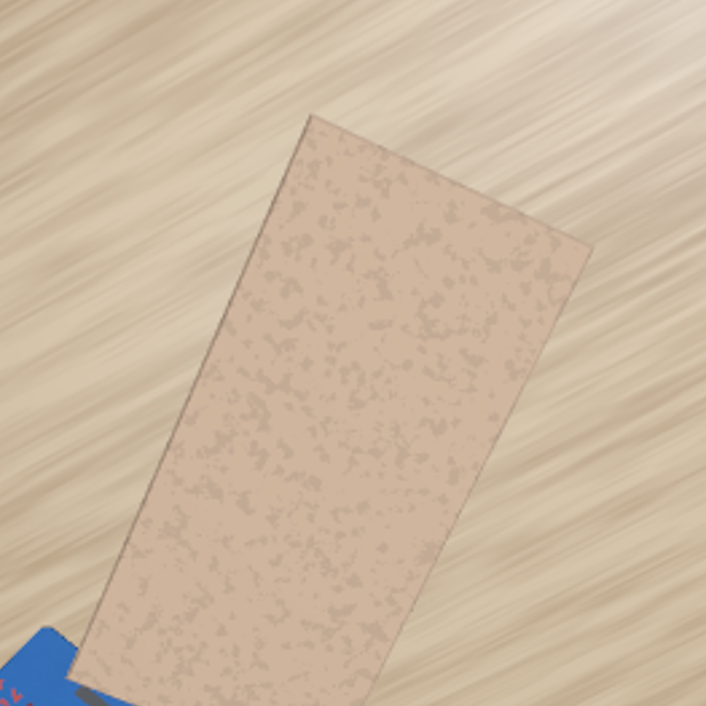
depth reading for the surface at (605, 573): 26.9 cm.
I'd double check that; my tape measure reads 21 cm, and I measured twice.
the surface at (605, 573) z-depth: 21 cm.
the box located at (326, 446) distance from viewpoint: 13.9 cm.
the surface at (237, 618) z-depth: 14.5 cm.
